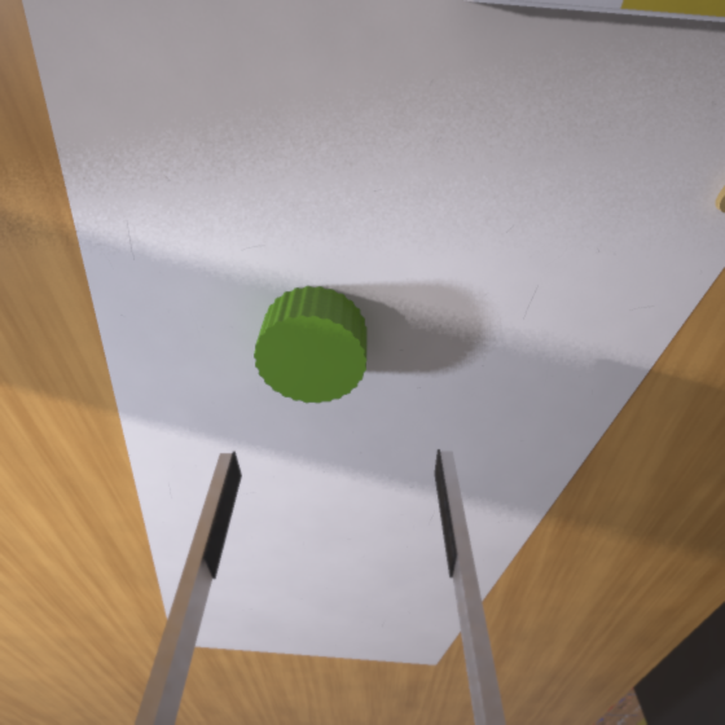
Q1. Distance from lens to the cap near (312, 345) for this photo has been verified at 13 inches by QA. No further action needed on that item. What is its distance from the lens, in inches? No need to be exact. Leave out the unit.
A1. 13

